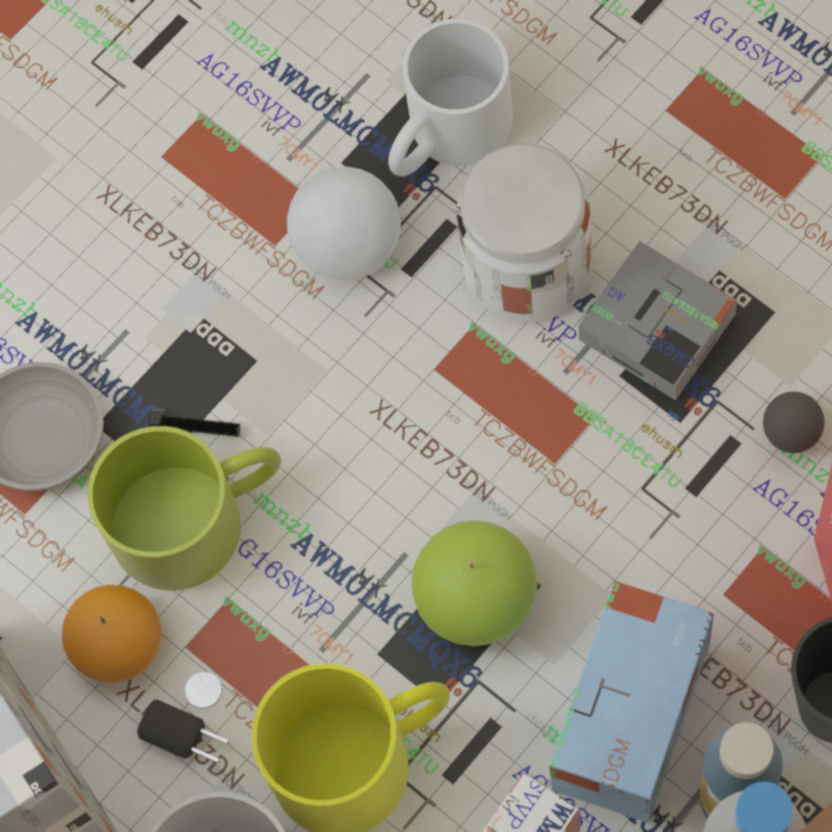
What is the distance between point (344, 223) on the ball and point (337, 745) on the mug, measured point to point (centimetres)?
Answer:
33cm
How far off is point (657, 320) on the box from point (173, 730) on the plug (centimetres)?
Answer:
40cm
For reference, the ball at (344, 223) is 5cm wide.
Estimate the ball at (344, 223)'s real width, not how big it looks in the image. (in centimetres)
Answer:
5cm
